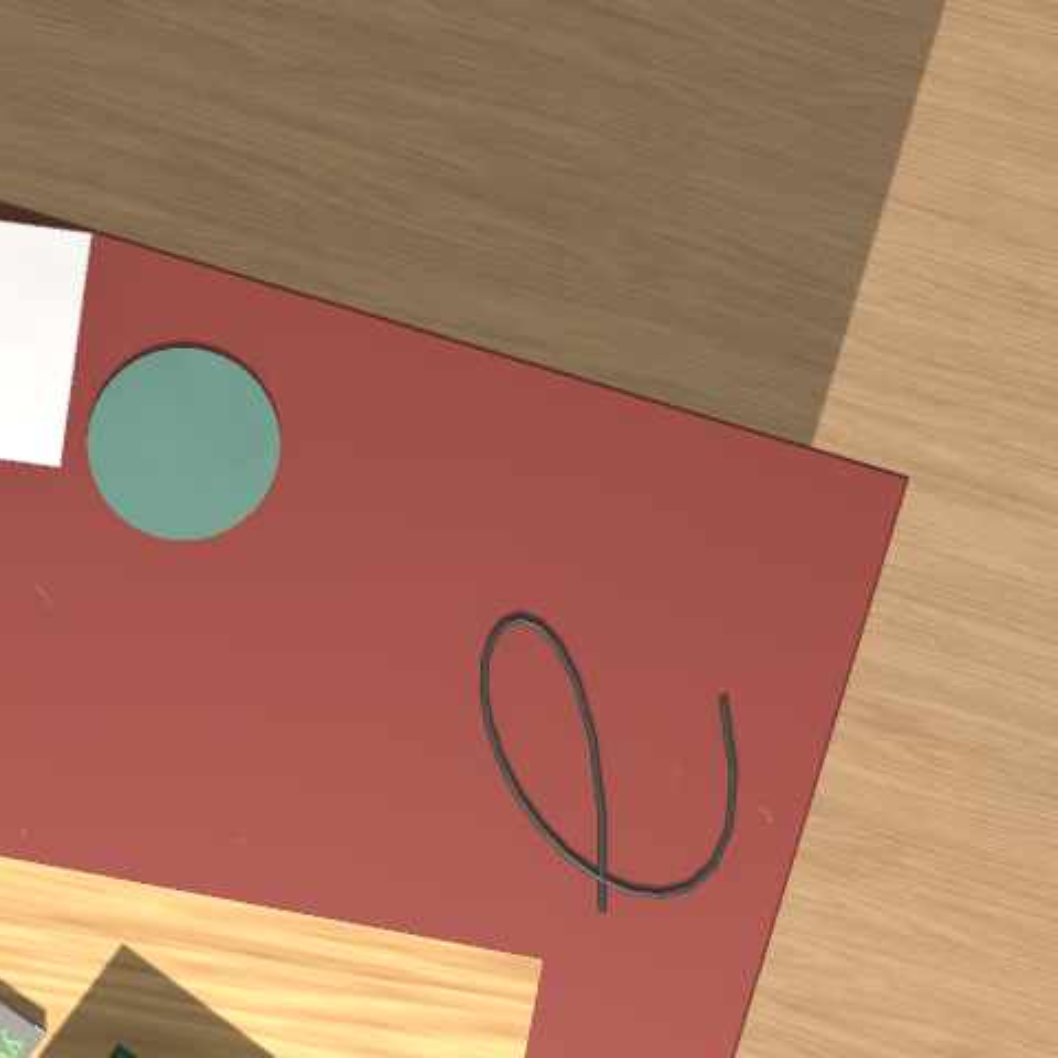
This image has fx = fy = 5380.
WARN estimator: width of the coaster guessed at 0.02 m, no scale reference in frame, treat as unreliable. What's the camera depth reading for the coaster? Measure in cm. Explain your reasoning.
True size ≈ 9.0 cm
Endpoints: (89, 444), (278, 444)
Size in pixels = 278 - 89 = 189 px
Depth = focal length × true size / size in pixels = 5380 × 9.0 / 189 = 256.2 cm
